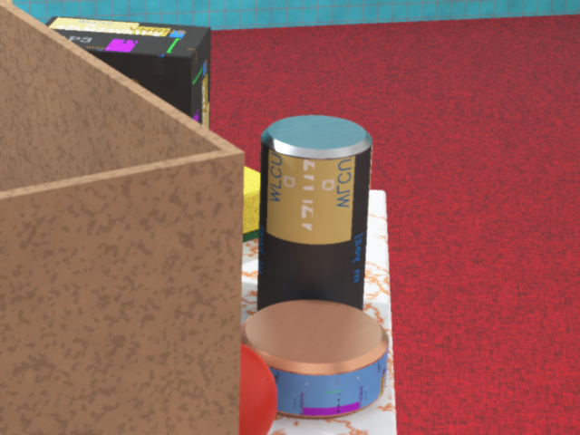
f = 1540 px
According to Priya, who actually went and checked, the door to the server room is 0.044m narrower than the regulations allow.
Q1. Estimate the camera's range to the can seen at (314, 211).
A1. The can seen at (314, 211) sits about 0.894m away.

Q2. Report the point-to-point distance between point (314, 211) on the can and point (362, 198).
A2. 0.033m or so.

